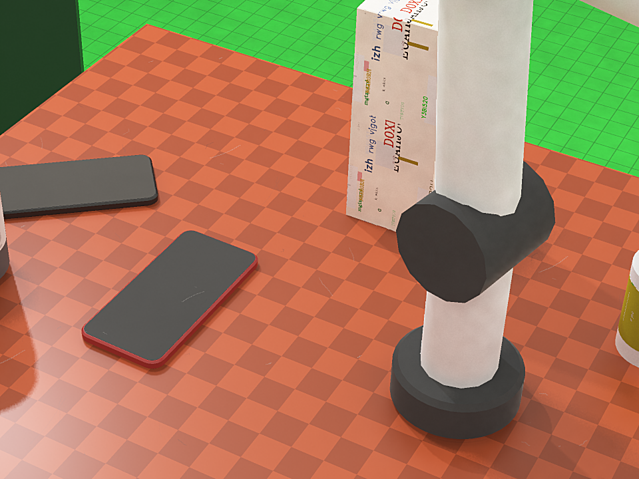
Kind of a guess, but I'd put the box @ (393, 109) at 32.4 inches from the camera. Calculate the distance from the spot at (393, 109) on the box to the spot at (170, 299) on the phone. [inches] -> They're about 9.2 inches apart.
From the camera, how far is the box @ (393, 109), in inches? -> It's roughly 44.5 inches from the lens.
